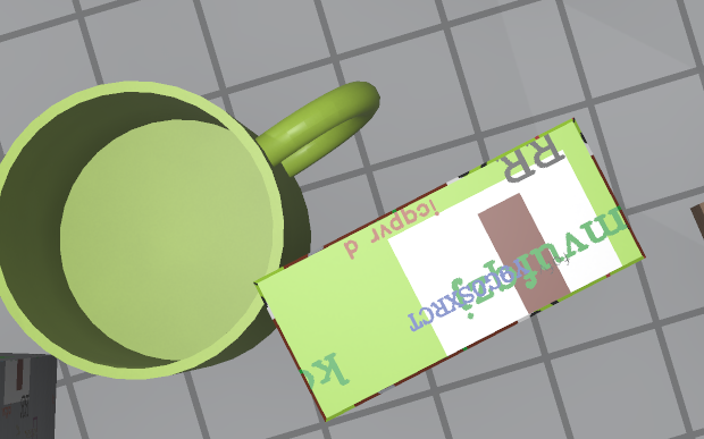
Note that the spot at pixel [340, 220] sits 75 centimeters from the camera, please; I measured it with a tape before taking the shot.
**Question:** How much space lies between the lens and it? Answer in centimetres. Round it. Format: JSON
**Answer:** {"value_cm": 75}

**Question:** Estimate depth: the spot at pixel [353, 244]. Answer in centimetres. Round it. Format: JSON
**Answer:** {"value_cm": 56}

